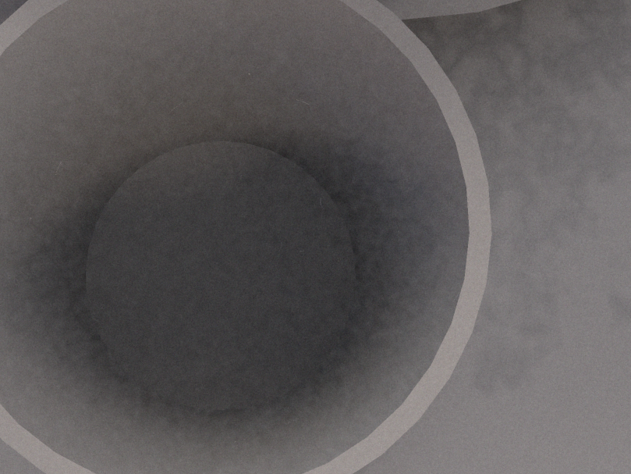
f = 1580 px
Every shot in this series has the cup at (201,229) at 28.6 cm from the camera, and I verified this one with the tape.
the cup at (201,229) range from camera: 28.6 cm
